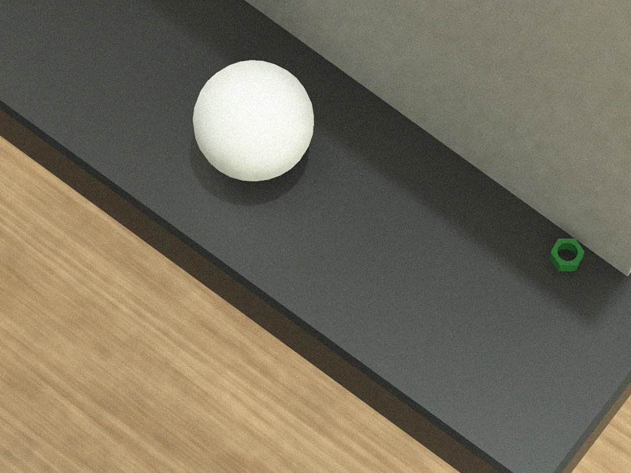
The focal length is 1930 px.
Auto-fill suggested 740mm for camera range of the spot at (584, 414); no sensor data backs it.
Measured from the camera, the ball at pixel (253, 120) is 614mm away.
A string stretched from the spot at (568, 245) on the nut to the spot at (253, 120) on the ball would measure 112mm.
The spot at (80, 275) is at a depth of 1423mm.
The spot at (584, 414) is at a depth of 612mm.
